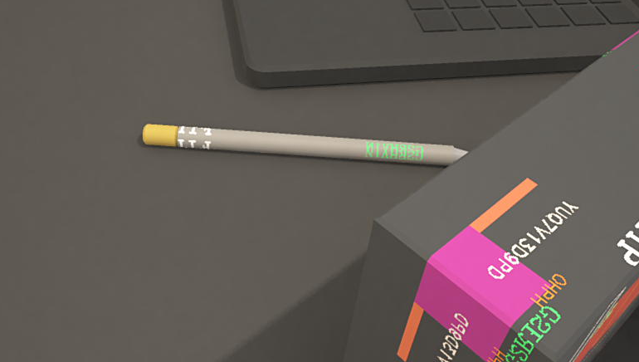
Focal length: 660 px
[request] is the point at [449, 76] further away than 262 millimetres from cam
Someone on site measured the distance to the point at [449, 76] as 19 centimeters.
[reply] nope
